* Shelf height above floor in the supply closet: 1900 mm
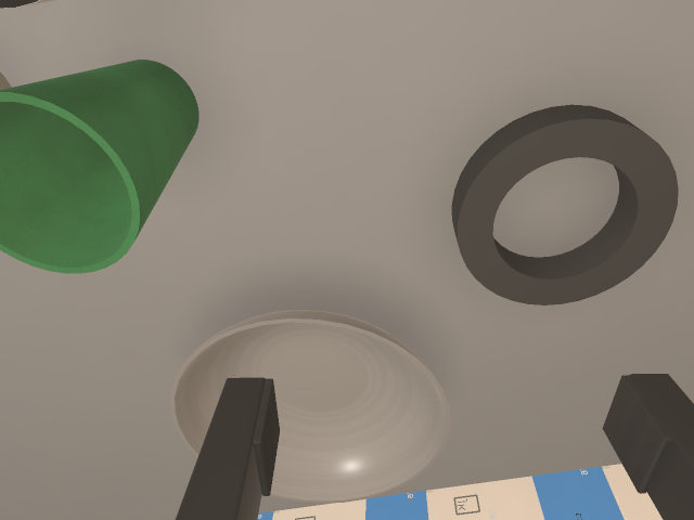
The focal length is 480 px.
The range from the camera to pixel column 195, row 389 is 346 mm.
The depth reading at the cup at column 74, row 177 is 231 mm.
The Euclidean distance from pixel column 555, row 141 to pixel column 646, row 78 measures 58 mm.
